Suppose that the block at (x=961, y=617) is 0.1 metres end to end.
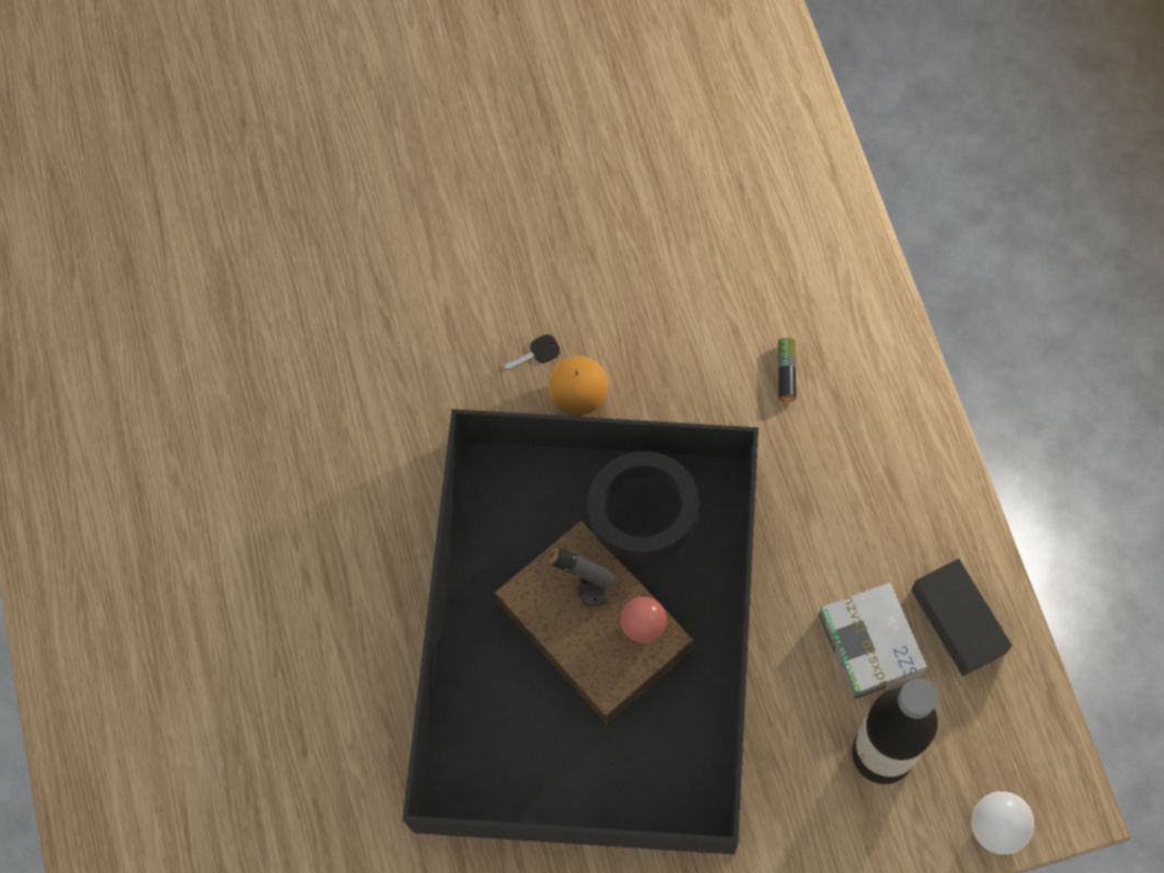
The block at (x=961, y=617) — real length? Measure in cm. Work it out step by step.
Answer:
True size ≈ 10.0 cm (your figure)
There's nothing to calculate: the length is 10.0 cm.
